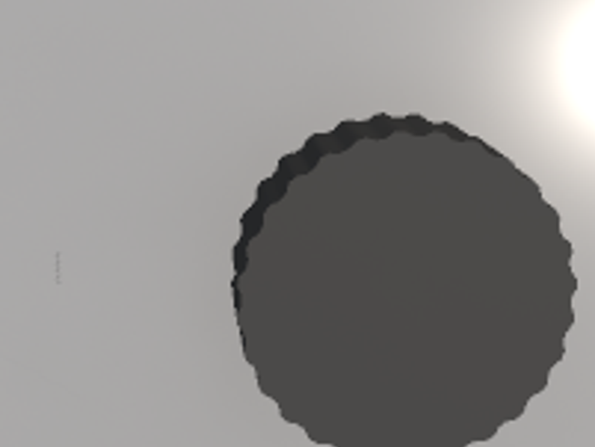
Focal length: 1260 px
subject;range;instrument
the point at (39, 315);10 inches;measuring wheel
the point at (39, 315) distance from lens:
10 inches
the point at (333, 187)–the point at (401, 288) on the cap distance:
1 inch
